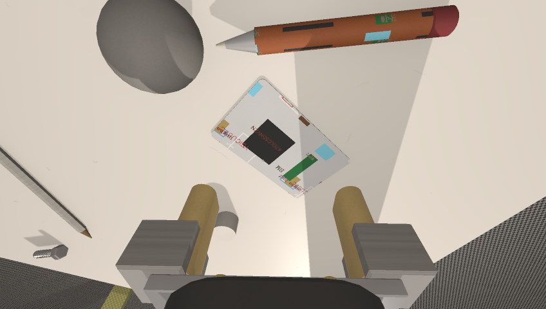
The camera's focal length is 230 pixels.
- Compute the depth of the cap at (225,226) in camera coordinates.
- 18.7cm
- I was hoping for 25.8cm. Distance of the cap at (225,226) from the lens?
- 18.7cm
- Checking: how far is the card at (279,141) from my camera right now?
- 15.6cm
